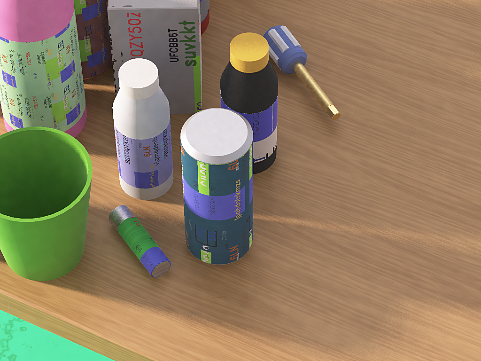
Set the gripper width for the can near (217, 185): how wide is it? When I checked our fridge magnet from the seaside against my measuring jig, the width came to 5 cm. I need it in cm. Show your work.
Distance from the camera: about 121.1 cm
Endpoints: (182, 186), (252, 186)
Size in pixels = 252 - 182 = 70 px
Focal length: about 1620 px
Actual size = distance from the camera * size in pixels / focal length = 121.1 * 70 / 1620 = 5.2 cm
